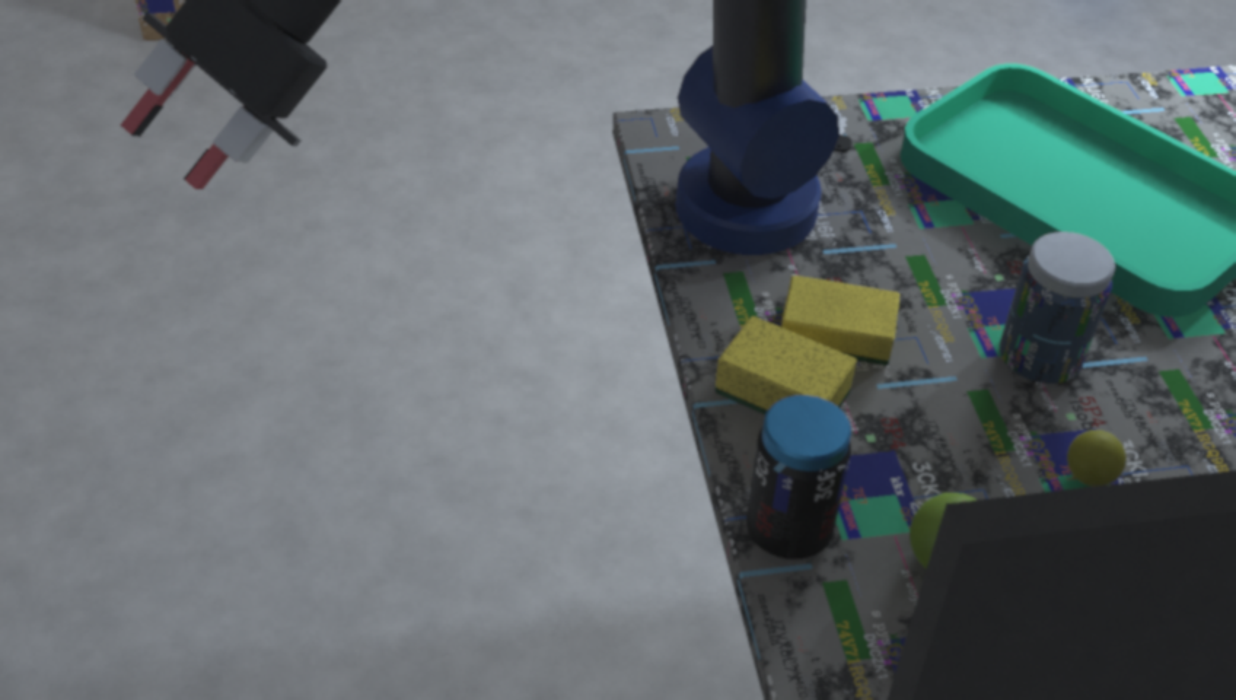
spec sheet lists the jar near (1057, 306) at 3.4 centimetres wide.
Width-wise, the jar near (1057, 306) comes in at 3.4 centimetres.
